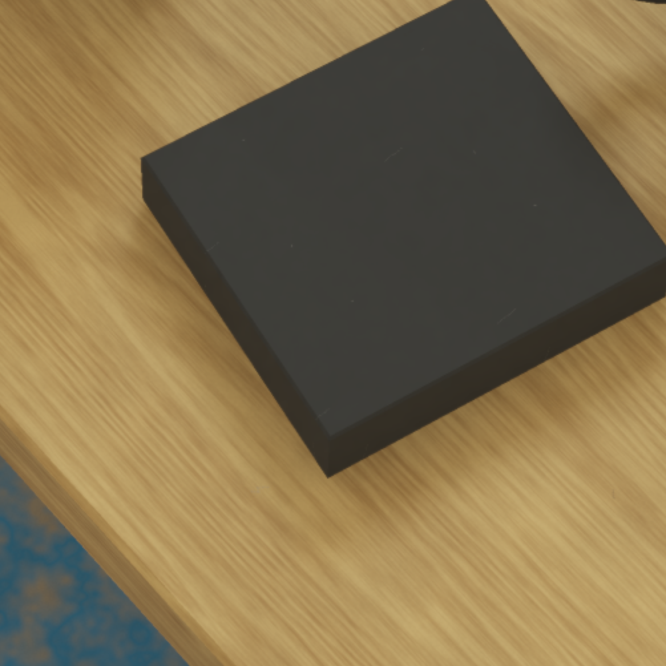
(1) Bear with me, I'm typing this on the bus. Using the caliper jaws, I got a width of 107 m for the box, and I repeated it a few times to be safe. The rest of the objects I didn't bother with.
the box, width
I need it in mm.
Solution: Roughly 107 millimeters. The 107 m figure must have the wrong number or unit.
